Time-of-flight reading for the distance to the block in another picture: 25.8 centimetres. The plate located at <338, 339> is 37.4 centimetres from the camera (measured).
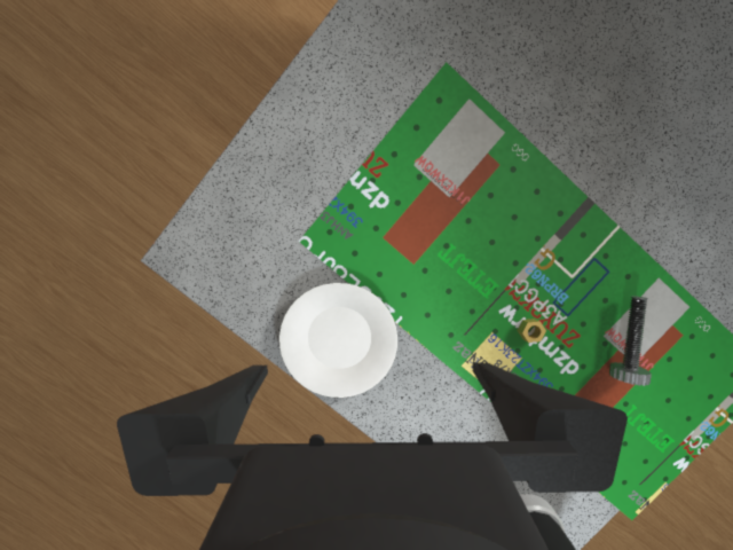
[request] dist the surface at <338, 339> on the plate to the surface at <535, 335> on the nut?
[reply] I get 24.9 centimetres.
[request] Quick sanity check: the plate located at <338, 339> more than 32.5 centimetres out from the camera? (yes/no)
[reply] yes
